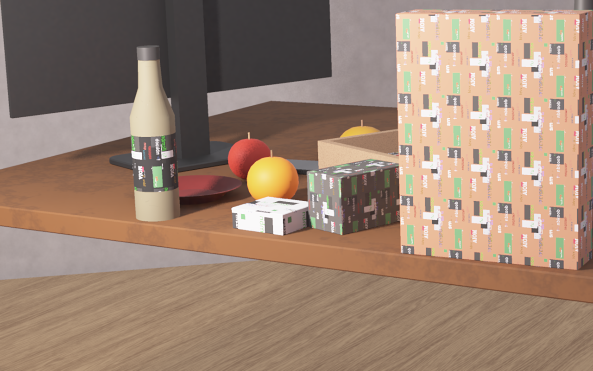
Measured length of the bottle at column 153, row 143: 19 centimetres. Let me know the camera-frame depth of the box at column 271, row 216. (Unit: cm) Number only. 137
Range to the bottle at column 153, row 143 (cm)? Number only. 144
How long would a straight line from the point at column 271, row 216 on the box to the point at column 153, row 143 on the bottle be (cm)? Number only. 16
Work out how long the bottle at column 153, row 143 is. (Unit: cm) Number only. 19
